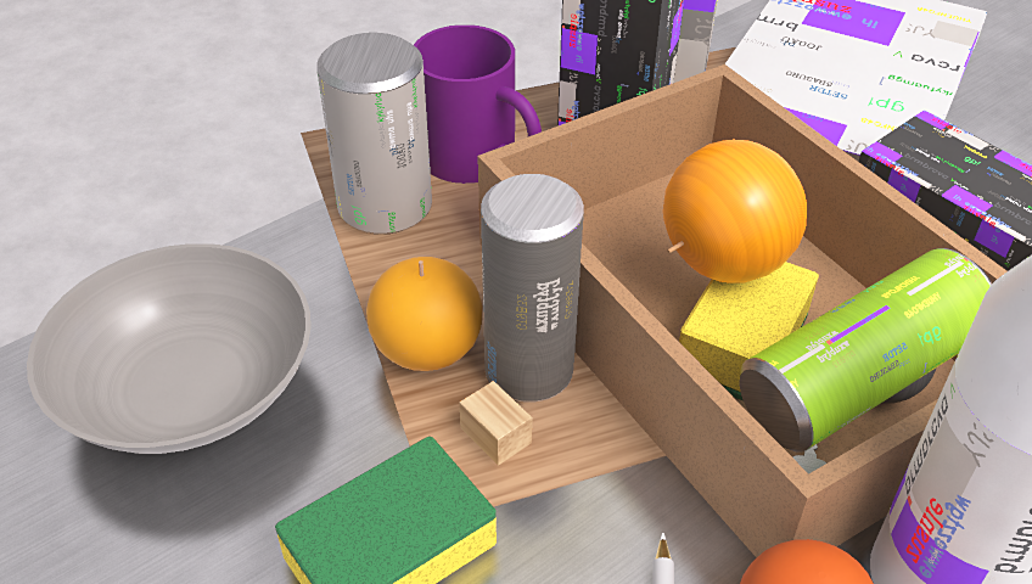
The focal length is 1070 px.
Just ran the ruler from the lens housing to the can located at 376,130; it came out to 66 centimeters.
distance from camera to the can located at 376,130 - 66 centimeters
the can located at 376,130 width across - 6 centimeters
